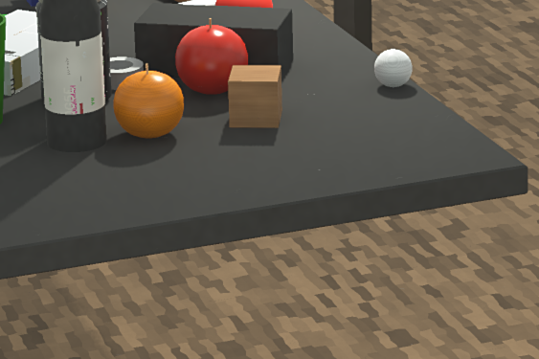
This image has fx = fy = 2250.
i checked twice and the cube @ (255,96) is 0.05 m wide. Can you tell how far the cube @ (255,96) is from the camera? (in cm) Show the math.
Real size = 5.0 cm, as given
Opposite edges: (229, 96), (280, 96)
Apparent size = 280 - 229 = 51 px
Depth = focal length * real size / apparent size = 2250 * 5.0 / 51 = 220.6 cm
